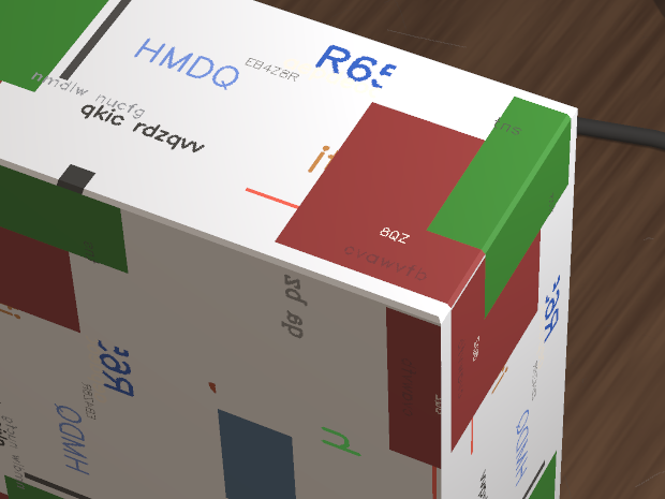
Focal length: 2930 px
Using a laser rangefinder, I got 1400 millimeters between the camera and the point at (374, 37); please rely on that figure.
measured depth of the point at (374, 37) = 1400 millimeters.
